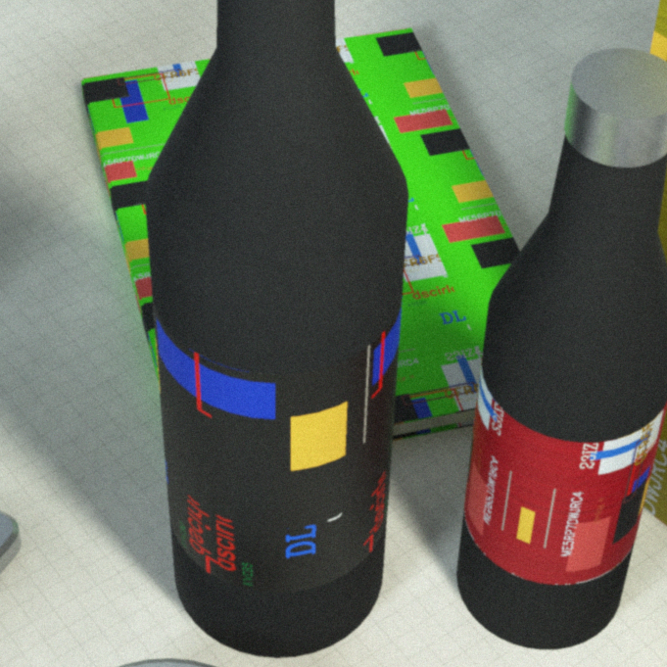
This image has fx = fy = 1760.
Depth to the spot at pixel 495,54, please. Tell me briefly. Roughly 33.3 in.
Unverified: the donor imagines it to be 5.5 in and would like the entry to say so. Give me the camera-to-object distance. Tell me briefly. Roughly 33.3 in.
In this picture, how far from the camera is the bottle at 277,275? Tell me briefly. Roughly 18.8 in.
